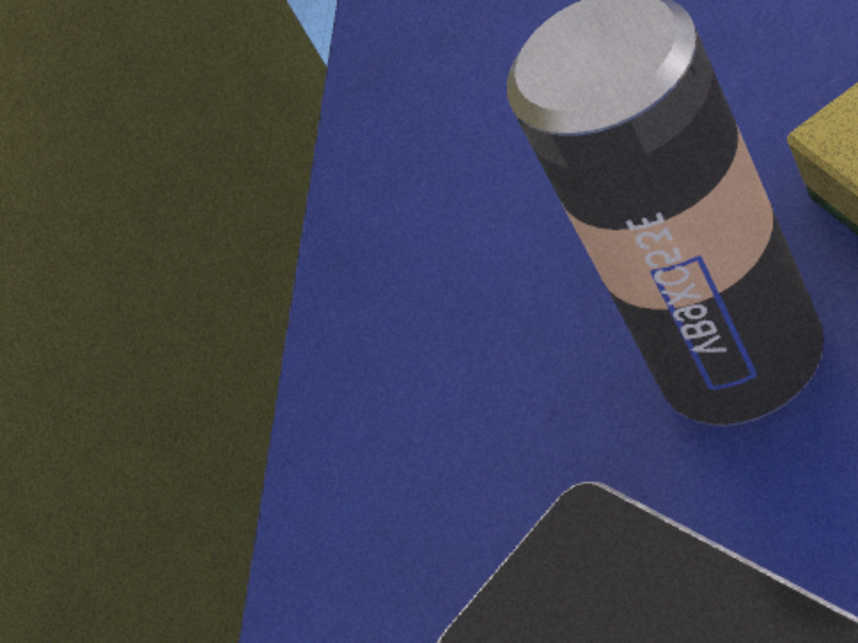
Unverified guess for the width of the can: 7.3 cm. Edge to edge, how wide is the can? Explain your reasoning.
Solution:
Distance: about 55.4 cm
Edges: (587, 251), (753, 168)
Span in the image = sqrt((753 - 587)^2 + (251 - 168)^2) = 186 px
Focal length: about 2020 px
Actual span = distance * span in the image / focal length = 55.4 * 186 / 2020 = 5.1 cm
